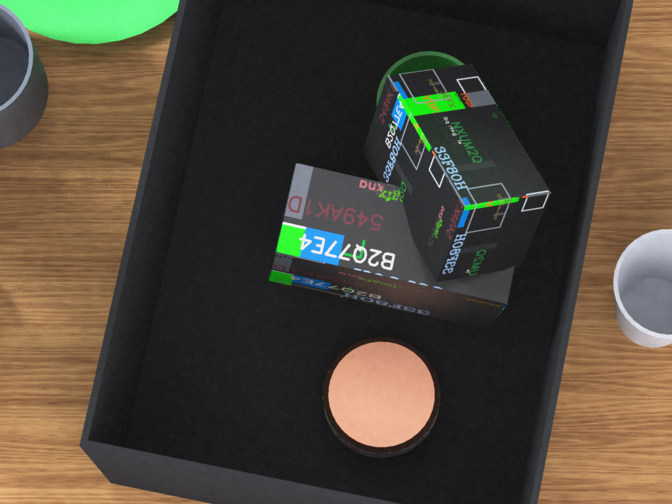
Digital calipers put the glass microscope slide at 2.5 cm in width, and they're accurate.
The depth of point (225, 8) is 204 cm.
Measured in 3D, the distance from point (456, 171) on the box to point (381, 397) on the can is 23 cm.
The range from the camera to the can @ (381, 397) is 194 cm.
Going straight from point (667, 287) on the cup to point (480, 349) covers 15 cm.
